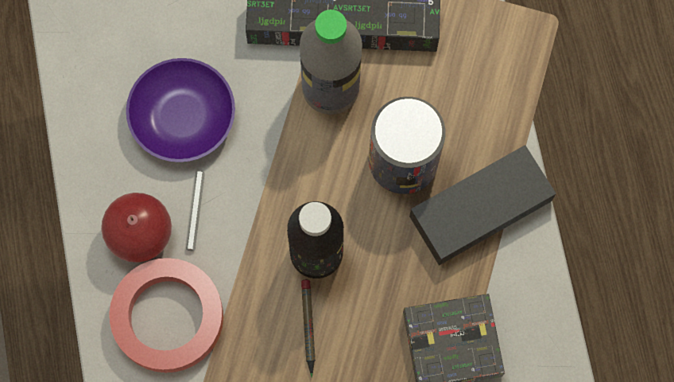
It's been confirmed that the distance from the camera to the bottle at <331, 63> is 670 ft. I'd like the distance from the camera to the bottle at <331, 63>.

That 670 ft doesn't fit this picture. I'd estimate 4.7 ft.

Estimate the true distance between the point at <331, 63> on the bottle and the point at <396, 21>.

Approximately 0.5 ft.

